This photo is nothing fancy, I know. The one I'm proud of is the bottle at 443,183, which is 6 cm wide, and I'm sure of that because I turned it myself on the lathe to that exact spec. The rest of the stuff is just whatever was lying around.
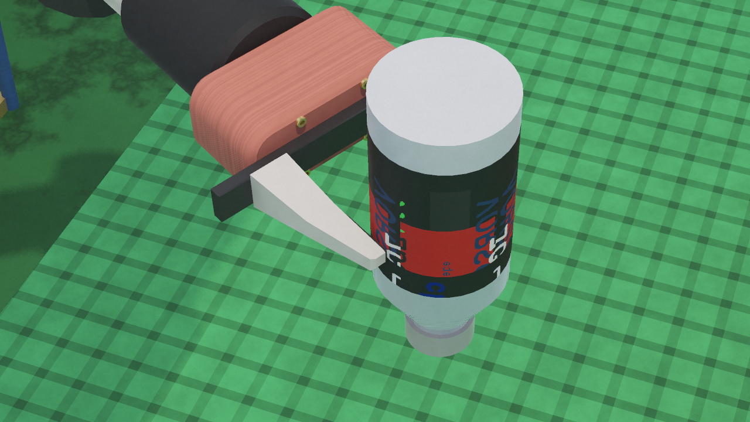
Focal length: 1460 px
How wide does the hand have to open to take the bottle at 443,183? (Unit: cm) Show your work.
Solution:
Physical span ≈ 6.0 cm (given)
There's nothing to calculate: the width is 6.0 cm.
